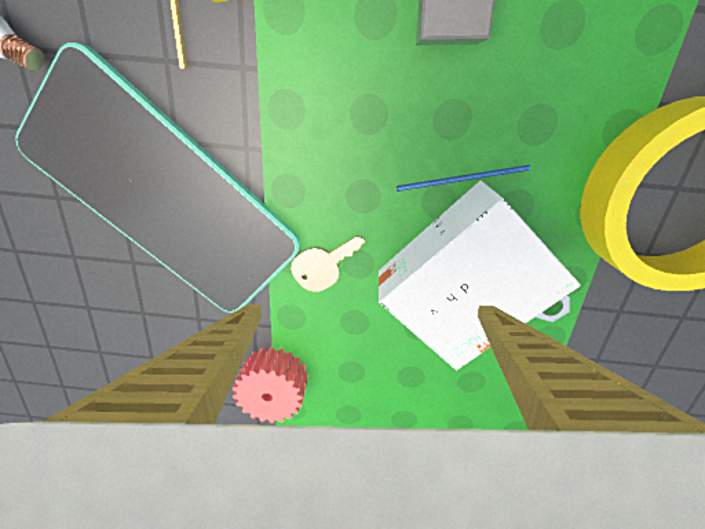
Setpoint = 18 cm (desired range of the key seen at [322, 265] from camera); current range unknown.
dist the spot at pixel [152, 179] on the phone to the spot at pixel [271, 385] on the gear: 15 cm
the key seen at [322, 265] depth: 22 cm
